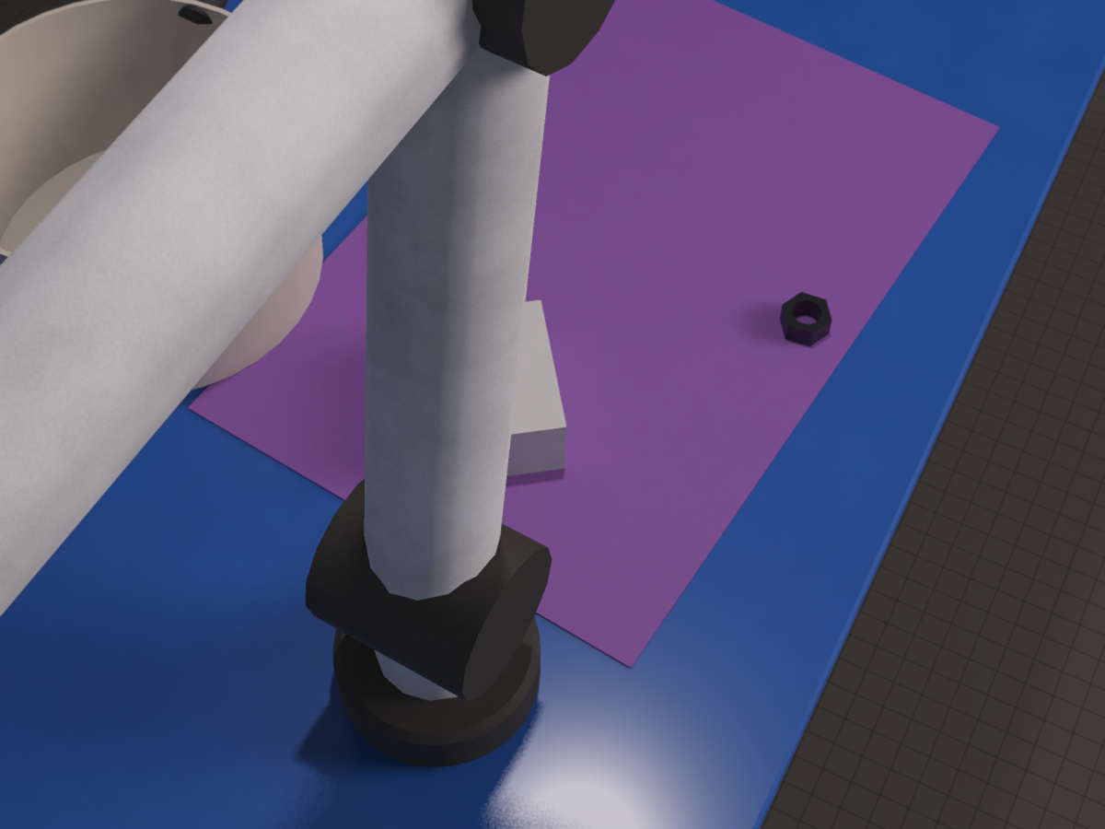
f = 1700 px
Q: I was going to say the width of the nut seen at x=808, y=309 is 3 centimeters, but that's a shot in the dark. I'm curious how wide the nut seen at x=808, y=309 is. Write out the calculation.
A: Distance from the camera: about 96.3 cm
Opposite edges: (781, 311), (830, 326)
Apparent size = sqrt((830 - 781)^2 + (326 - 311)^2) = 51 px
Physical size = distance from the camera * apparent size / focal length = 96.3 * 51 / 1700 = 2.9 cm
